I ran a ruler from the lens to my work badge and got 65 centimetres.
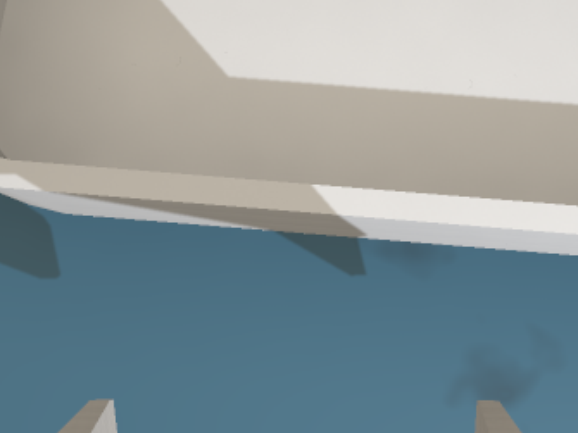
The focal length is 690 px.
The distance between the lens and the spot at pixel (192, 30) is 18 centimetres.
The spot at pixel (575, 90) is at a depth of 17 centimetres.
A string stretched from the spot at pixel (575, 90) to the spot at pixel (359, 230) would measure 6.8 centimetres.
